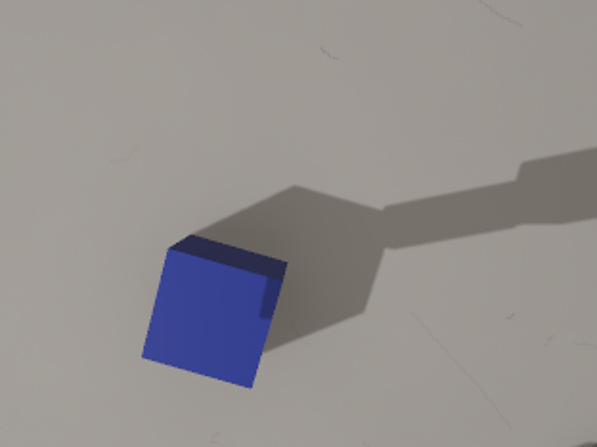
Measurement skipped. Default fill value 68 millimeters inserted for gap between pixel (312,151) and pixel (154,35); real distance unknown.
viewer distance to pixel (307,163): 167 millimeters
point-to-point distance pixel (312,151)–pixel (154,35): 50 millimeters
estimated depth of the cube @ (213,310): 143 millimeters
